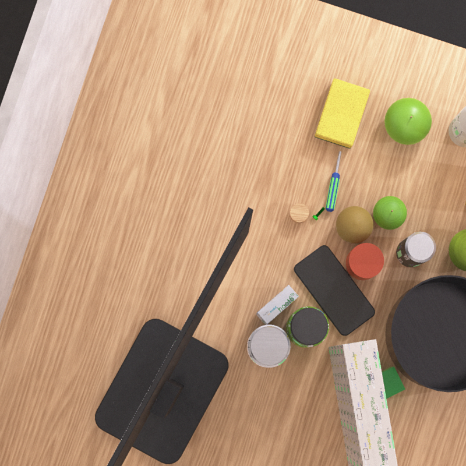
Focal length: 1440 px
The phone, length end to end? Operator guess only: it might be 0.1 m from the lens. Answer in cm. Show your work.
Distance ≈ 256.7 cm
Edge pixels: (308, 255), (360, 325)
Apparent size = √((360 − 308)² + (325 − 255)²) = 87 px
Physical size = distance × apparent size / focal length = 256.7 × 87 / 1440 = 15.5 cm
